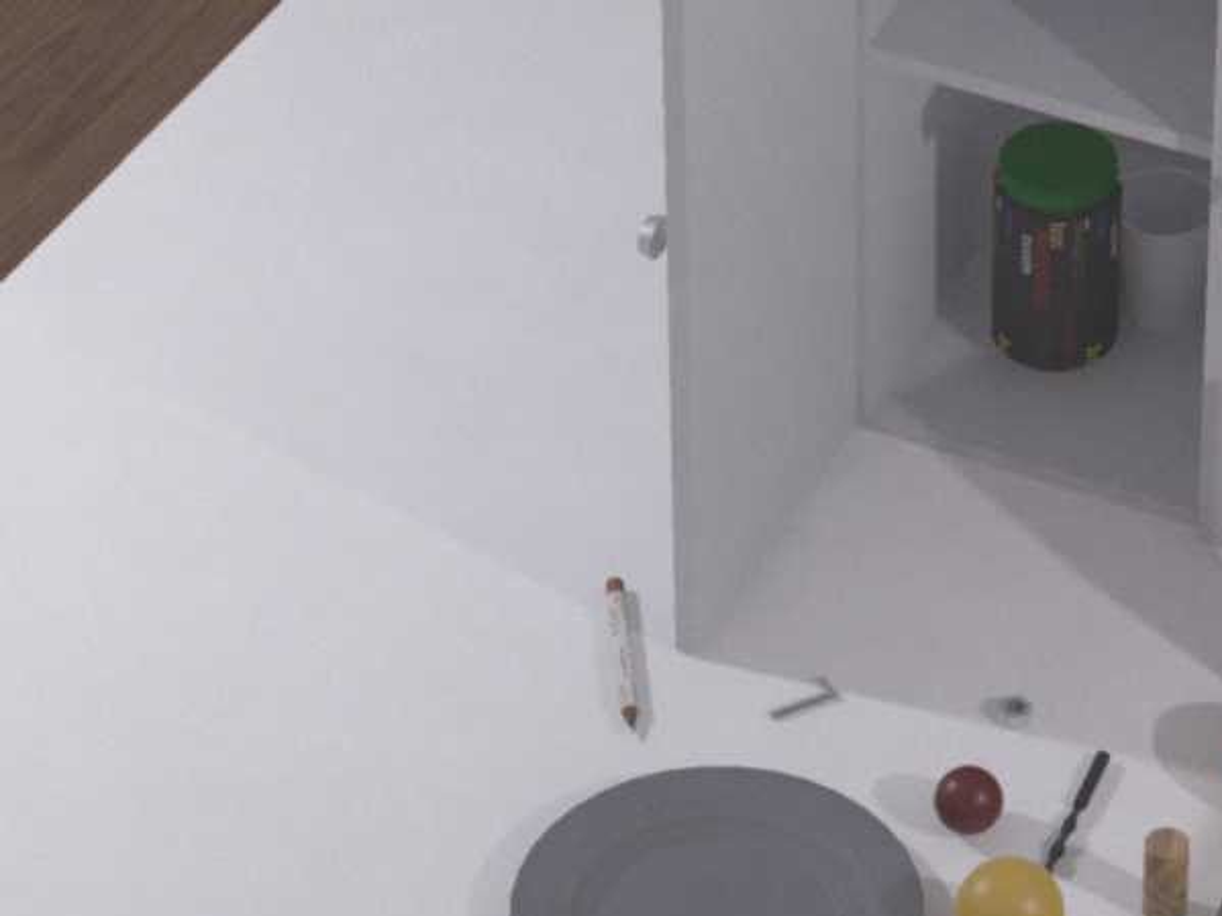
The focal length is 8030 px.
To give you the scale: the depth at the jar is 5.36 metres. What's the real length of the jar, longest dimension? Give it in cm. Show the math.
Distance: about 536.0 cm (as stated)
Edges: (1056, 121), (1056, 370)
Span in the image = 370 - 121 = 249 px
Real span = distance * span in the image / focal length = 536.0 * 249 / 8030 = 16.6 cm
